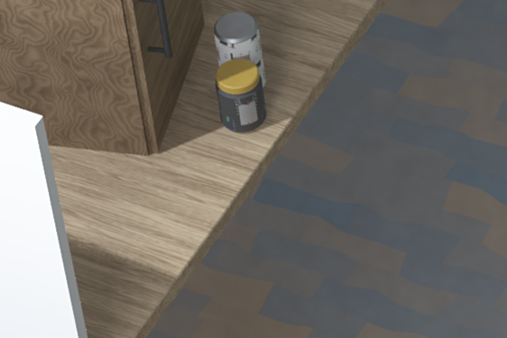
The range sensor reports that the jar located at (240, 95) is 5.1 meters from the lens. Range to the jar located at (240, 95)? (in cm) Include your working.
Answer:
Depth: about 510.0 cm (your figure)
So the depth is 510.0 cm.
